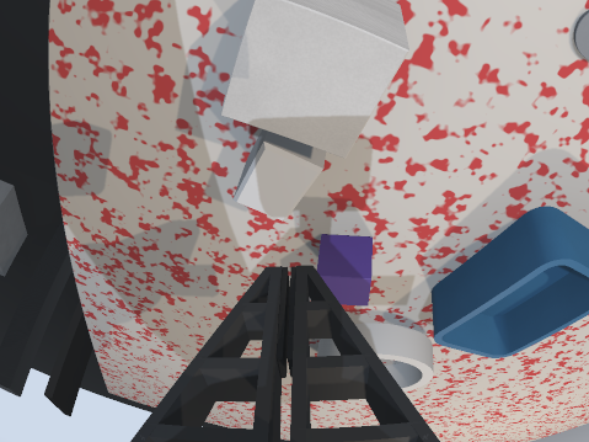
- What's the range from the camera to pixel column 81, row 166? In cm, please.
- around 19.4 centimetres
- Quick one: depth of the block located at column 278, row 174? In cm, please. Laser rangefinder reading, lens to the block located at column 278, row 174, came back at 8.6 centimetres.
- 8.6 centimetres
